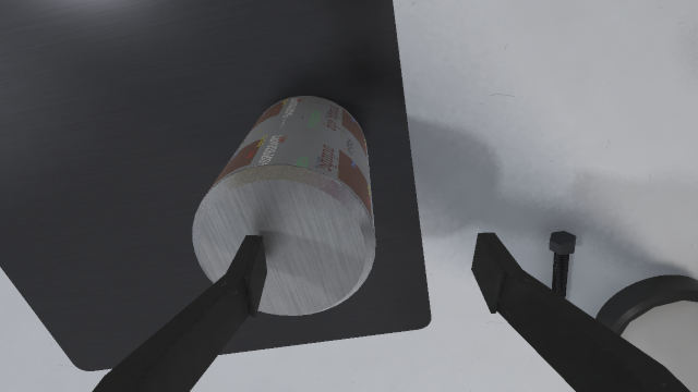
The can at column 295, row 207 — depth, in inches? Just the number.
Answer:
5.8
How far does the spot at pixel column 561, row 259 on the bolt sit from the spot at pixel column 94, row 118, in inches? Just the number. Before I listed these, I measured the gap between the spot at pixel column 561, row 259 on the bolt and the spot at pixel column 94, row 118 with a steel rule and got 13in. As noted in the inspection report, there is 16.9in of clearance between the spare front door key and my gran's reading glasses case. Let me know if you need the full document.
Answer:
13
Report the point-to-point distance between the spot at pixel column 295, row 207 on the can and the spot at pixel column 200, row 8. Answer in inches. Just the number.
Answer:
5.7
